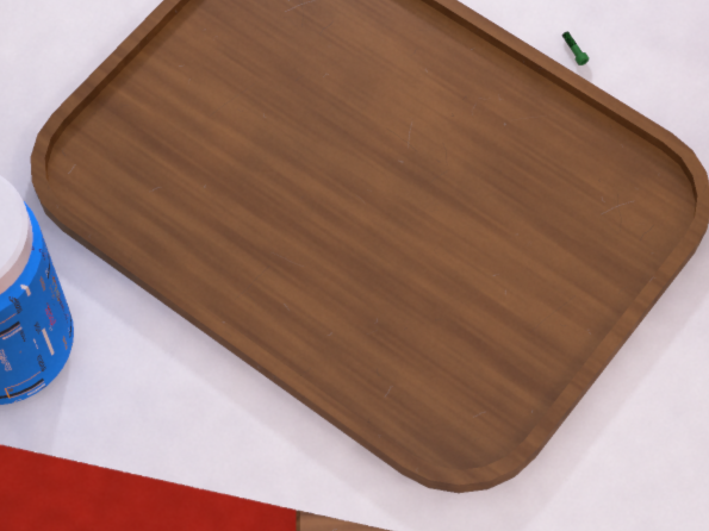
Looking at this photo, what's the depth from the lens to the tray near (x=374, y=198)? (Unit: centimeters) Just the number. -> 89
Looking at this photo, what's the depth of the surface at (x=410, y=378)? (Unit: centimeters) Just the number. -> 85
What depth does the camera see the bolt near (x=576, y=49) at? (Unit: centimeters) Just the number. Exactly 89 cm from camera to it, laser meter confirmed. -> 89
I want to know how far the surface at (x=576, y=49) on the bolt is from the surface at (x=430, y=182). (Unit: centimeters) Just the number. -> 10
